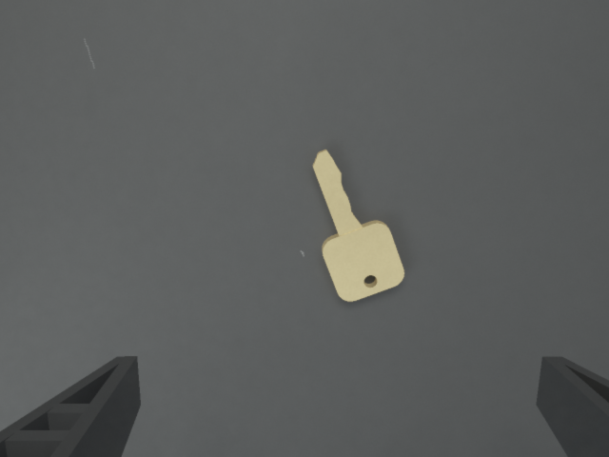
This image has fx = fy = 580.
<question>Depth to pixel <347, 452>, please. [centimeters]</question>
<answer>Pixel <347, 452> sits about 19 cm away.</answer>
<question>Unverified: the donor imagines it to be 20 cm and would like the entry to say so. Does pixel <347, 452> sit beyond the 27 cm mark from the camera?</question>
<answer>No</answer>
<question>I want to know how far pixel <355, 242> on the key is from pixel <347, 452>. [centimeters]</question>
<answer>About 7 cm, straight-line.</answer>
